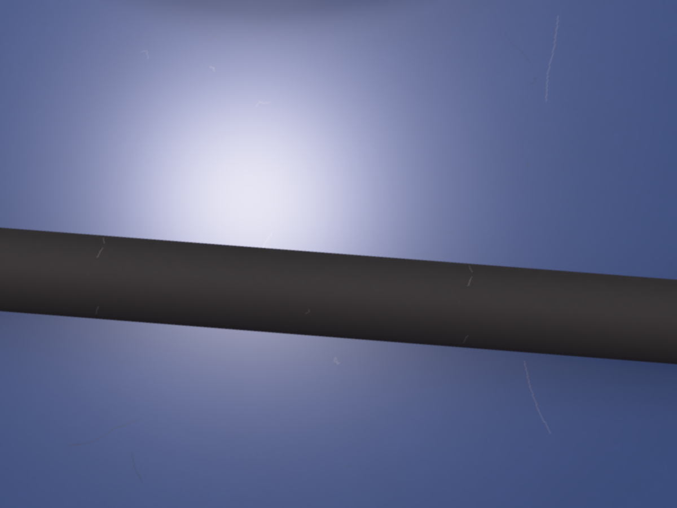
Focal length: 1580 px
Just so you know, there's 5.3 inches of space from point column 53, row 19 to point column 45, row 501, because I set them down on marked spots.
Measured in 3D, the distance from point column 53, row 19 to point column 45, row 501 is 5.3 inches.
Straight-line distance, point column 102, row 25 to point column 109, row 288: 3.1 inches.
